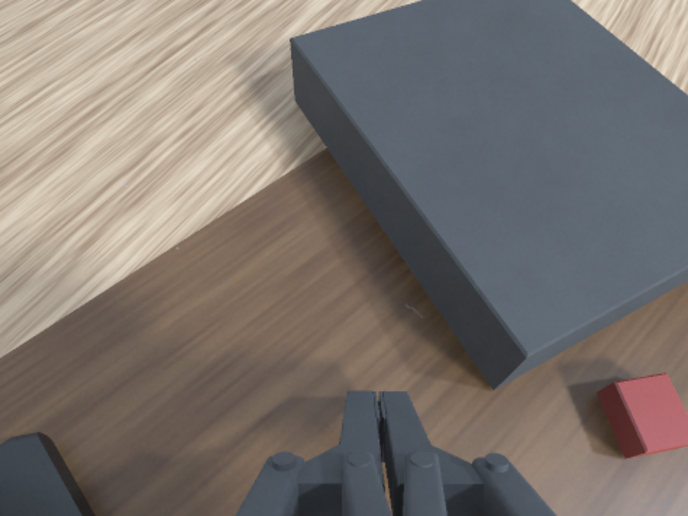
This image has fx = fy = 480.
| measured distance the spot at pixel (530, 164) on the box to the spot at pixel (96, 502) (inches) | 6.6 |
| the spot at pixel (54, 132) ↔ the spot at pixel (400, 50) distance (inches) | 5.8 |
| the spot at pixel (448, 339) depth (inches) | 6.2 |
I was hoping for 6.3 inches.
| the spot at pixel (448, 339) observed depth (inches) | 6.2 |
